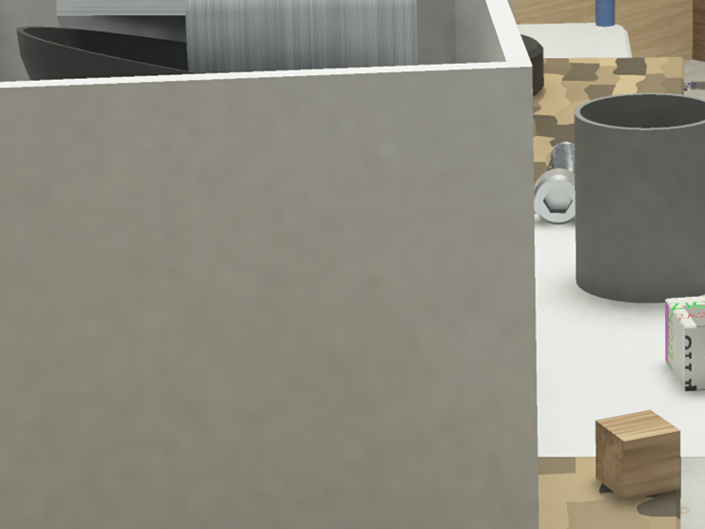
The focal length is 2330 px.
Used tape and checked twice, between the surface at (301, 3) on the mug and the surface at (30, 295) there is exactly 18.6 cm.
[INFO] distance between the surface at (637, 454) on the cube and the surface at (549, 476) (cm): 5
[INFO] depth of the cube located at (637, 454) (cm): 101.2
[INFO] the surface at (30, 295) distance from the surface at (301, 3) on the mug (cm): 18.6
